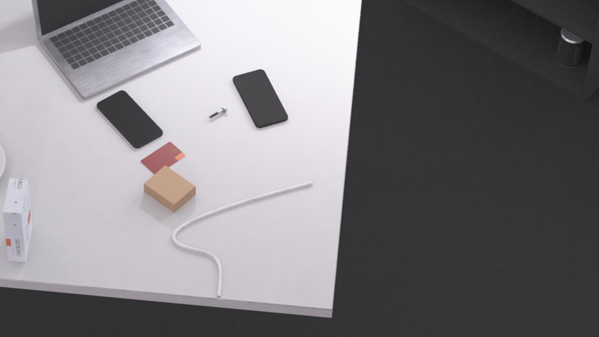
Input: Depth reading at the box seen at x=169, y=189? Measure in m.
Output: 4.5 metres
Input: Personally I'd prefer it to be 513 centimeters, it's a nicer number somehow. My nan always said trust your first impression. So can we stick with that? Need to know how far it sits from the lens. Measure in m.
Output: 4.5 metres
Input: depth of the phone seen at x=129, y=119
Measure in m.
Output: 4.65 metres
